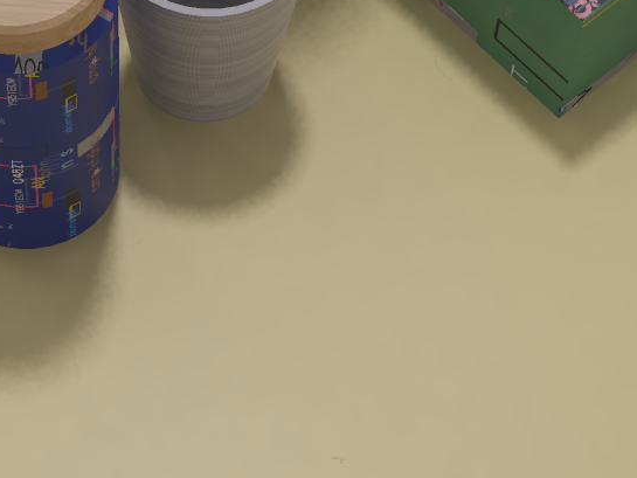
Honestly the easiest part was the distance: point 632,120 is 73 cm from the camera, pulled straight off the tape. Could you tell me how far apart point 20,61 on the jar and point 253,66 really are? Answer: I get 9 cm.
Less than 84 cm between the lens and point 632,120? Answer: Yes.
